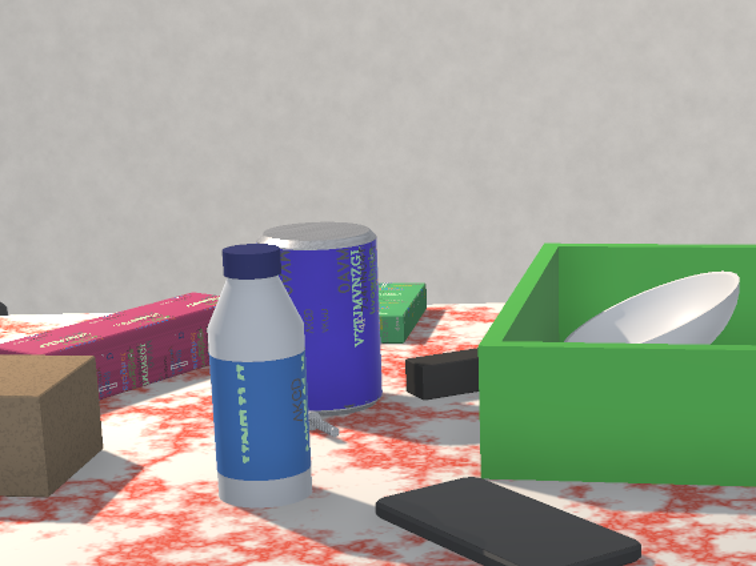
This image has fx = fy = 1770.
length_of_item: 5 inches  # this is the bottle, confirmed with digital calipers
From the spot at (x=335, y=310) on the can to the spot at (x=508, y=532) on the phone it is 10 inches.
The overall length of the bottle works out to 5 inches.
